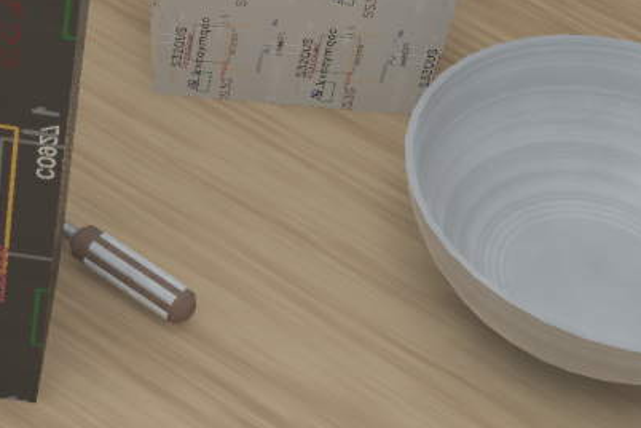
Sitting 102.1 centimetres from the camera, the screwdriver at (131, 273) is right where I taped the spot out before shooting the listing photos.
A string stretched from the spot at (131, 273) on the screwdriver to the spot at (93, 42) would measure 19.8 centimetres.
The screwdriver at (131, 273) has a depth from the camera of 102.1 centimetres.
